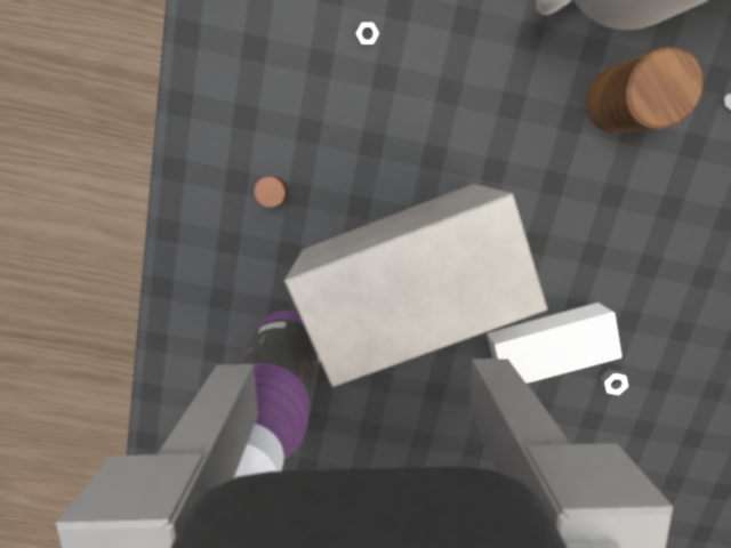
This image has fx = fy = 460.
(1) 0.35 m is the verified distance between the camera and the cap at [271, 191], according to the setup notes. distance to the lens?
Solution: 0.35 m
